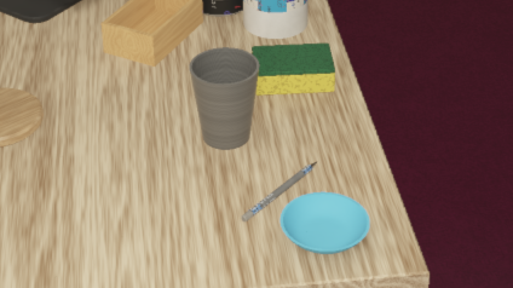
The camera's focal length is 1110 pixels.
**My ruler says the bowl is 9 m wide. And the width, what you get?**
It looks closer to 9cm, so I'd double-check that 9 m.

